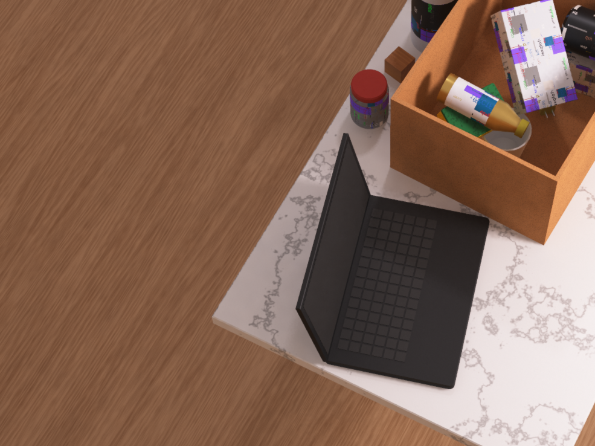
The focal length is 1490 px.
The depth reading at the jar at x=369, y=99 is 2.53 metres.
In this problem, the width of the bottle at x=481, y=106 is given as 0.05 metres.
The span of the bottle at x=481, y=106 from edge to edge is 0.05 metres.
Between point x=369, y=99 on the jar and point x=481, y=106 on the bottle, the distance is 0.2 metres.
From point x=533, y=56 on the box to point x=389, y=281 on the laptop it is 0.43 metres.
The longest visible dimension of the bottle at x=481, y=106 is 0.15 metres.
